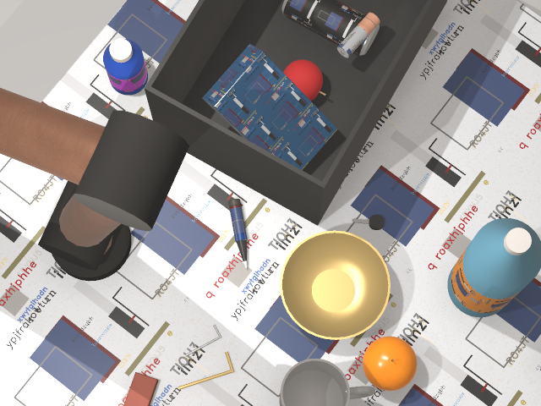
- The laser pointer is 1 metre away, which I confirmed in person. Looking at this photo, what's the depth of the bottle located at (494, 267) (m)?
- Approx. 1.69 metres
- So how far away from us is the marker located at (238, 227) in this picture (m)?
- Approx. 1.95 metres
